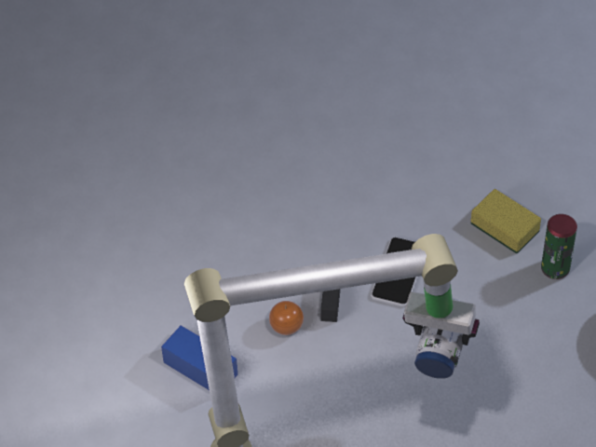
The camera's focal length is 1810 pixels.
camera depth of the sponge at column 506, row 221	3.33 metres
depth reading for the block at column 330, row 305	3.22 metres
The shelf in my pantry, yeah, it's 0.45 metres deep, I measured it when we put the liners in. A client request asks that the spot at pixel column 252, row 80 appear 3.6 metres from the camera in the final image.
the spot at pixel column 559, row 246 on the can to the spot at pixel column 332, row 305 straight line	0.41 metres
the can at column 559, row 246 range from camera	3.21 metres
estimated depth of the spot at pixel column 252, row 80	3.61 metres
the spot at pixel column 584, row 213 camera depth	3.39 metres
